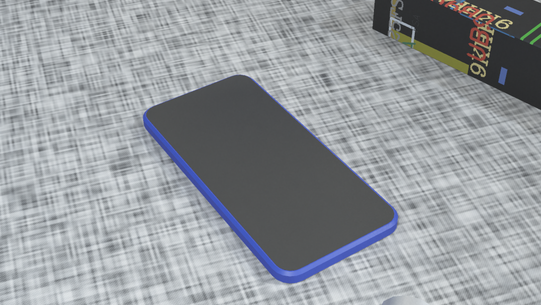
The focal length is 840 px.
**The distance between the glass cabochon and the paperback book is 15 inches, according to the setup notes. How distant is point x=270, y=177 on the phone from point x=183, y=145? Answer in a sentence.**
A straight line from point x=270, y=177 on the phone to point x=183, y=145 would be 2.1 inches long.

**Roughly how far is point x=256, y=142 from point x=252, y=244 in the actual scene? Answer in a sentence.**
The direct distance between point x=256, y=142 and point x=252, y=244 works out to 2.9 inches.

